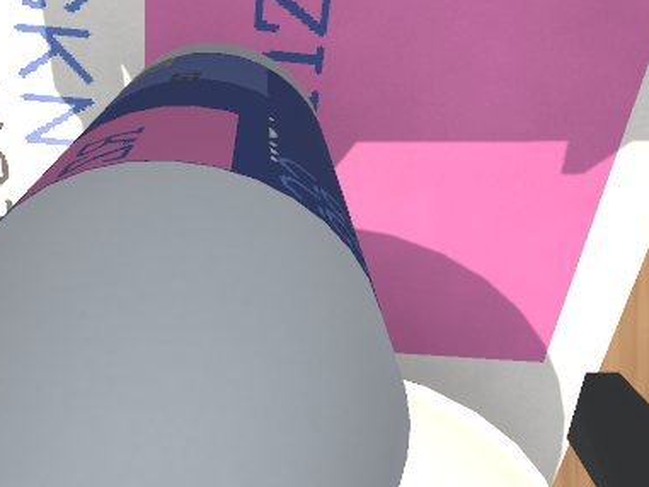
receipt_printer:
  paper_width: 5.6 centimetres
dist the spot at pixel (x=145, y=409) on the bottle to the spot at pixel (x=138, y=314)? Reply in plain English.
The Euclidean distance from the spot at pixel (x=145, y=409) on the bottle to the spot at pixel (x=138, y=314) measures 0.7 centimetres.
